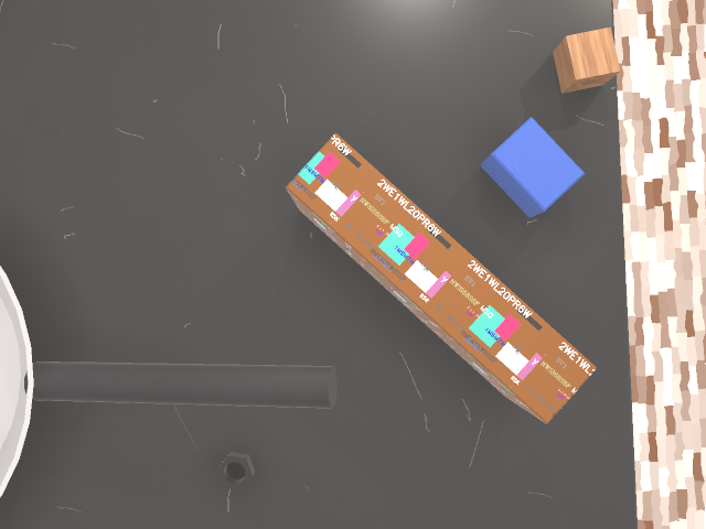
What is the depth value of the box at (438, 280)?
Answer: 32.7 centimeters
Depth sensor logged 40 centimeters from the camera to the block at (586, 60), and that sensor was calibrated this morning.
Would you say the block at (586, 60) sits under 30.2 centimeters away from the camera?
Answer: nope
